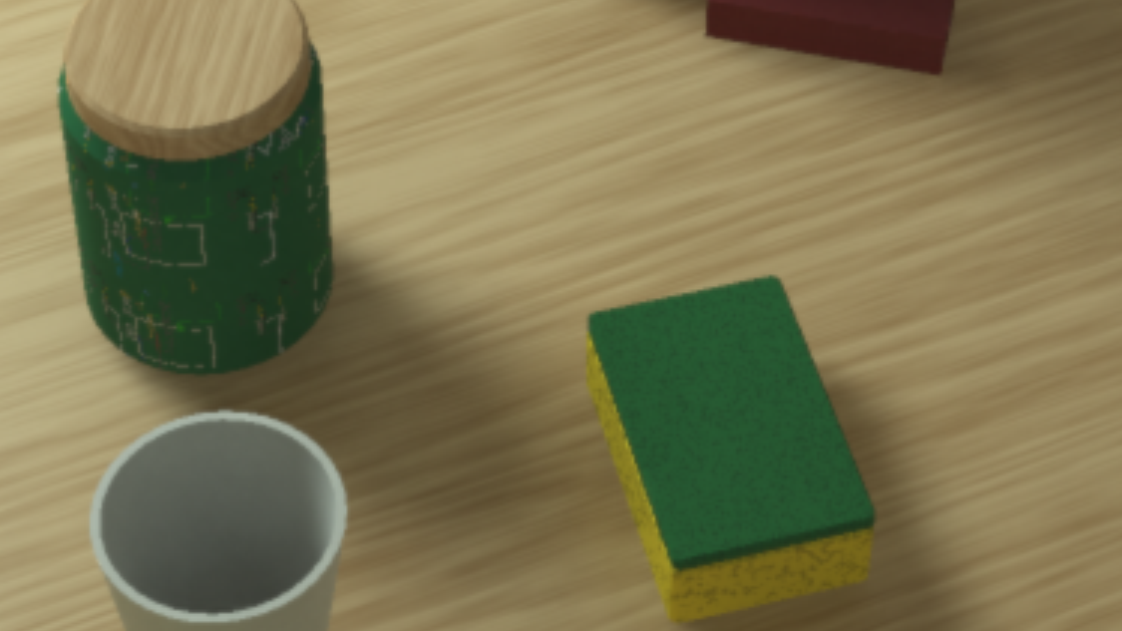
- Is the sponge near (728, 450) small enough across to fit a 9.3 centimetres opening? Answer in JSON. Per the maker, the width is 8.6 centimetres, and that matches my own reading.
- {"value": true}
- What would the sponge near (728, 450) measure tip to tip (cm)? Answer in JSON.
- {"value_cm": 12.8}
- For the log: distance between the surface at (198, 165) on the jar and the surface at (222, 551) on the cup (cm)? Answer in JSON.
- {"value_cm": 14.6}
